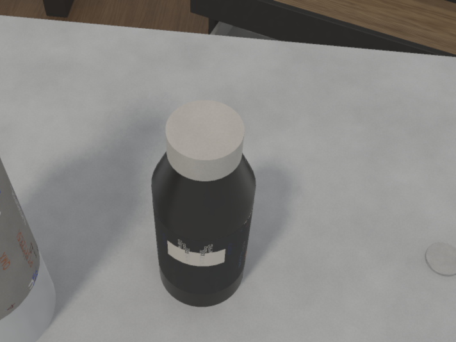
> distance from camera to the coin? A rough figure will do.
~0.32 metres
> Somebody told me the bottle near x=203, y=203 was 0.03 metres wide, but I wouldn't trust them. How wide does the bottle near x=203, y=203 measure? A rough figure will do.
~0.04 metres
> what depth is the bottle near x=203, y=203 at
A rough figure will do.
~0.24 metres
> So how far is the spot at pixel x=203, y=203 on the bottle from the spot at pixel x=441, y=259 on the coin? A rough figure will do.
~0.16 metres
